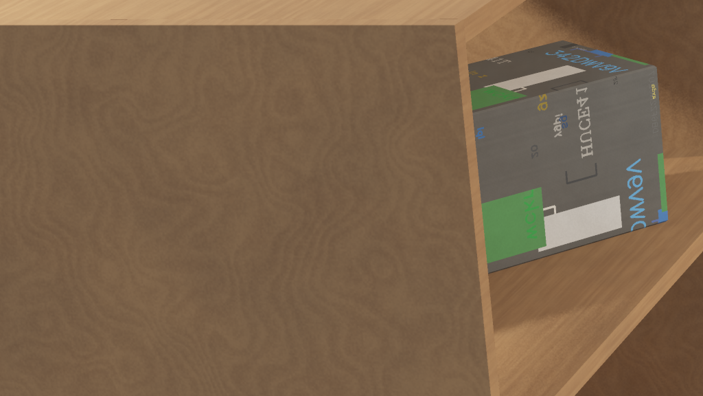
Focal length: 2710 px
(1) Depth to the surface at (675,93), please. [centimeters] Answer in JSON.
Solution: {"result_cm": 123.8}
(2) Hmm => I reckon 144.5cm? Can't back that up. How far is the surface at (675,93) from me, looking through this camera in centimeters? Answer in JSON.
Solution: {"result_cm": 123.8}
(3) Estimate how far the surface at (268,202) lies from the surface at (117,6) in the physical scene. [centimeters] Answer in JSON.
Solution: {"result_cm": 9.4}
